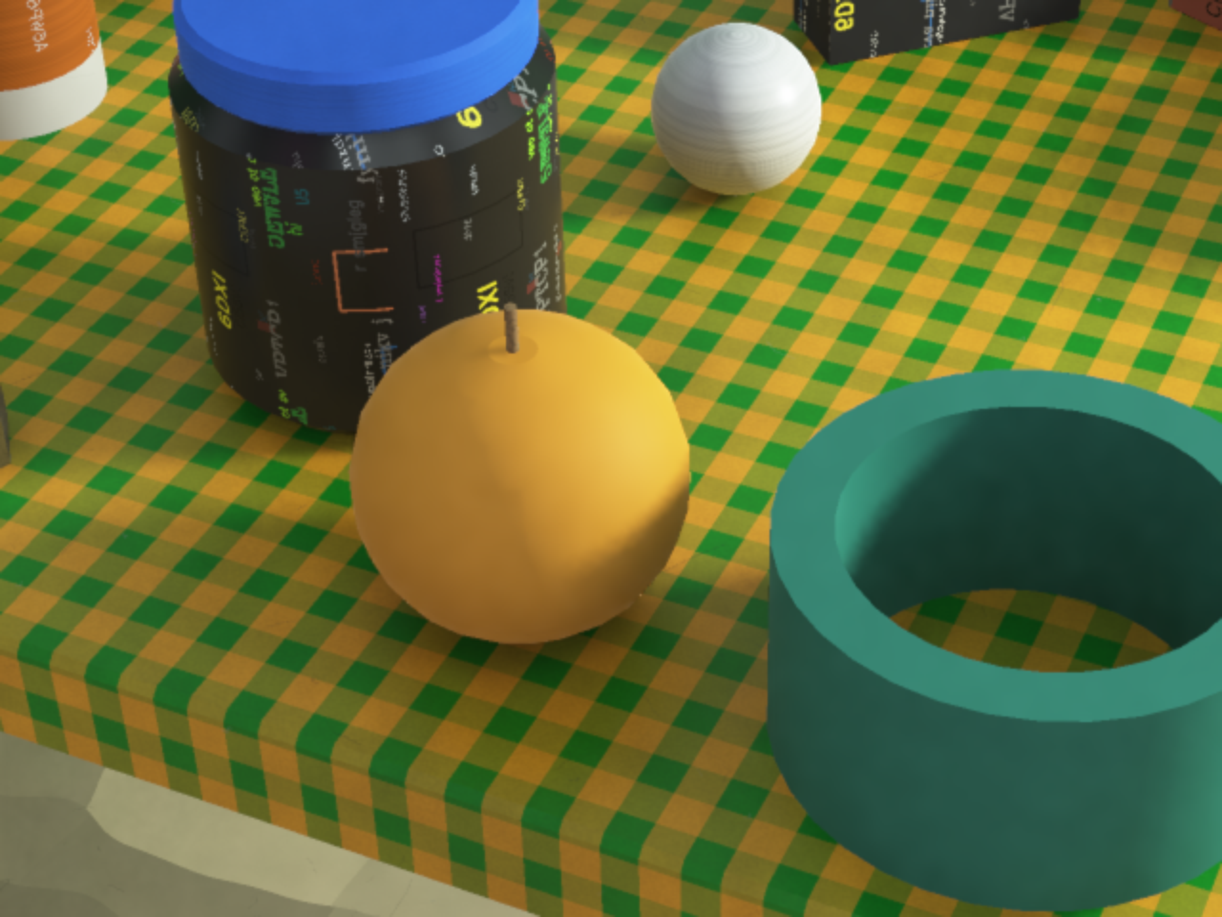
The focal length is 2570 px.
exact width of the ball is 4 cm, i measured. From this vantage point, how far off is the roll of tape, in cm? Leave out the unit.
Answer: 42
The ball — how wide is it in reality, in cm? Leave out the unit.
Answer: 4
